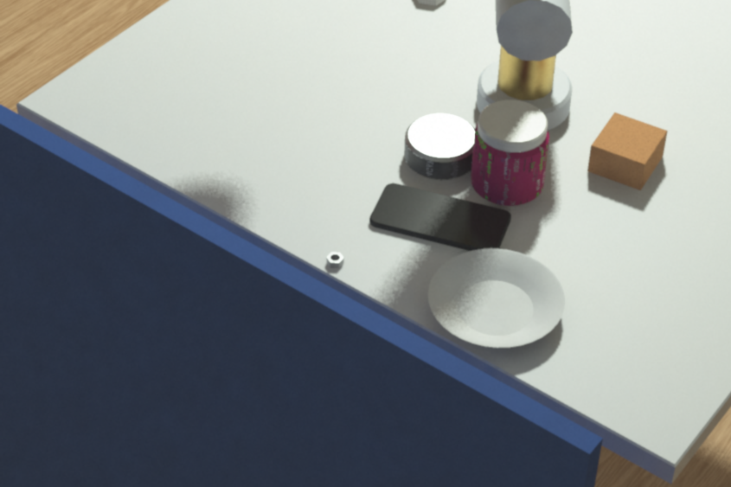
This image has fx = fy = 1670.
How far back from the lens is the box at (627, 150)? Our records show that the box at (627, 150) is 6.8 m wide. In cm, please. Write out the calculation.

6.8 m can't be right, so I'll go by the picture.
Real size ≈ 7.9 cm
Opposite edges: (595, 139), (658, 162)
Size in the image = sqrt((658 - 595)^2 + (162 - 139)^2) = 67 px
Distance from the camera = focal length * real size / size in the image = 1670 * 7.9 / 67 = 196.9 cm
